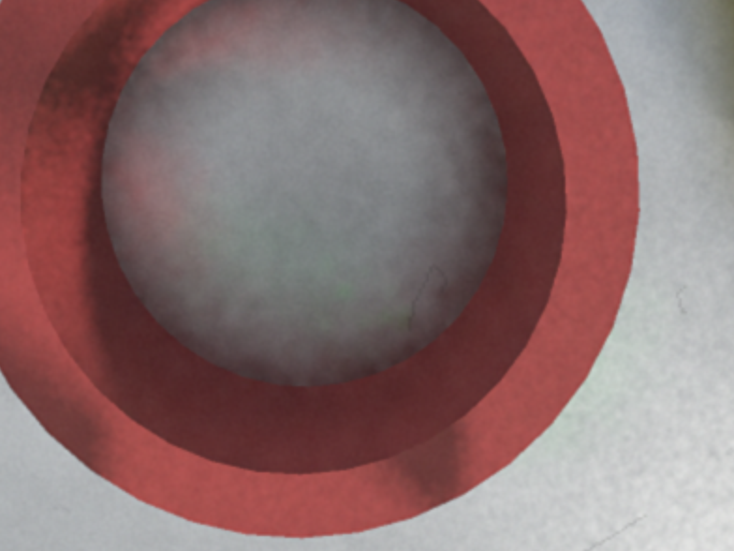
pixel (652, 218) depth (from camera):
18.6 cm
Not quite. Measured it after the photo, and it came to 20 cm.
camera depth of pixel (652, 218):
20 cm
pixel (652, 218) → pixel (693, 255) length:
1.2 cm
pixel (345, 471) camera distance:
15.3 cm
